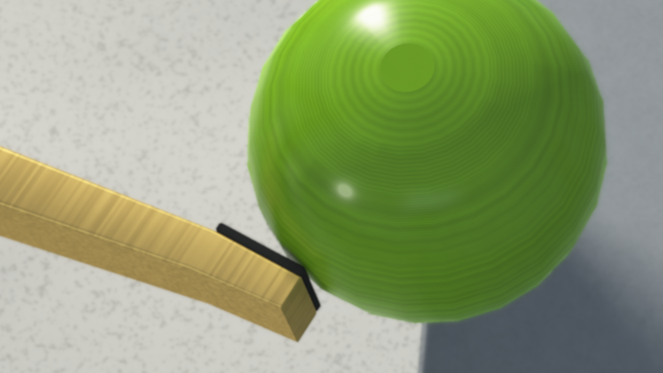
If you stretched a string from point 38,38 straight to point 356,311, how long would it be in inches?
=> Straight line: 7 inches.
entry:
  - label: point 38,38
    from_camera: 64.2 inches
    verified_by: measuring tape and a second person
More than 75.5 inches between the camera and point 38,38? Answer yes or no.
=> no
